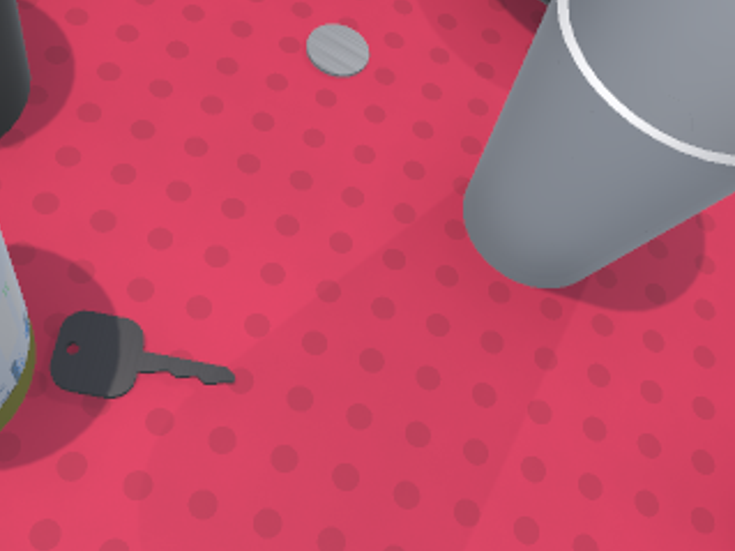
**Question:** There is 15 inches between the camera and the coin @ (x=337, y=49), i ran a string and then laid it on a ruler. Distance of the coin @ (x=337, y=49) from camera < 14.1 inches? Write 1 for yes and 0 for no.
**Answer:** 0

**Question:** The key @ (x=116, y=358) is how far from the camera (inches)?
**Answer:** about 11.4 inches

